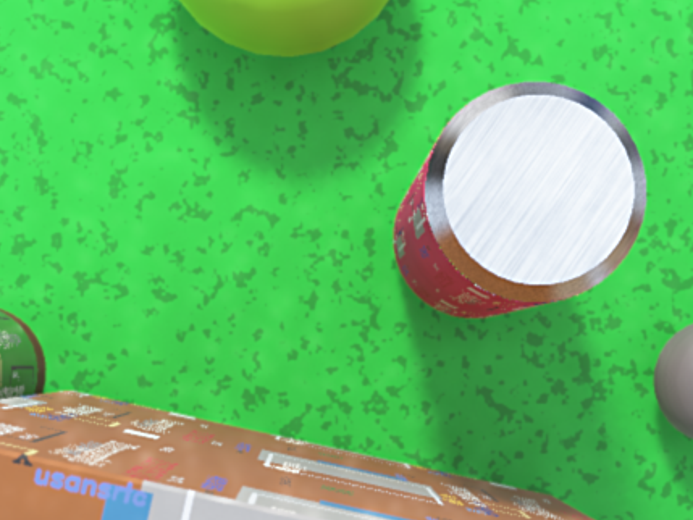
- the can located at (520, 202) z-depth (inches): 12.6
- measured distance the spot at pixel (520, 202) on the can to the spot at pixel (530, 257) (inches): 0.5
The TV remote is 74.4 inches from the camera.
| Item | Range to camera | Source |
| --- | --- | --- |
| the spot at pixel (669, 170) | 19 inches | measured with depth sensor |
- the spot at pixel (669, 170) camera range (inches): 19
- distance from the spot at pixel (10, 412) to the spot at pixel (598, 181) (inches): 6.2
